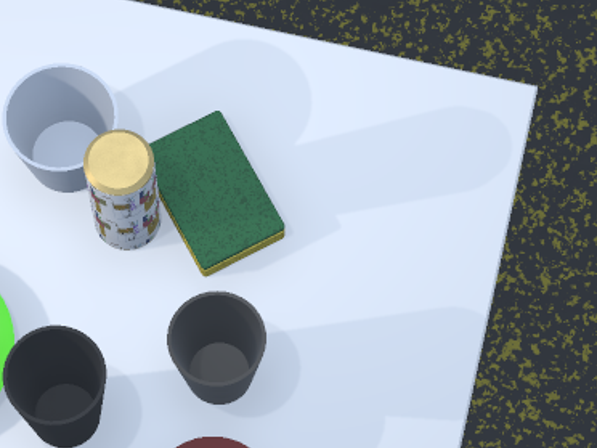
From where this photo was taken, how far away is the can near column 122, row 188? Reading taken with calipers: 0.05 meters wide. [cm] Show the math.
Real size ≈ 5.0 cm, as given
Edge pixels: (89, 194), (155, 185)
Size in the image = √((155 - 89)² + (194 - 185)²) = 67 px
Focal length ≈ 2740 px
Depth = focal length · real size / size in the image = 2740 · 5.0 / 67 = 204.5 cm
